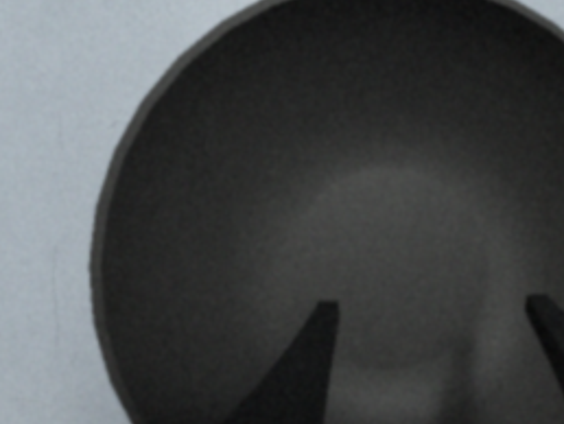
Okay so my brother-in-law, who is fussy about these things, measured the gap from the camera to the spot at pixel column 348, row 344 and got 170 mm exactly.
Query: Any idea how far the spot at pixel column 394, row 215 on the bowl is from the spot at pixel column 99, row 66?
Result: ~123 mm
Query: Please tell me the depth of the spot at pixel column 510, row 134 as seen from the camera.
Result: ~163 mm
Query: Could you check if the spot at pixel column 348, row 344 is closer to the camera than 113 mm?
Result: No
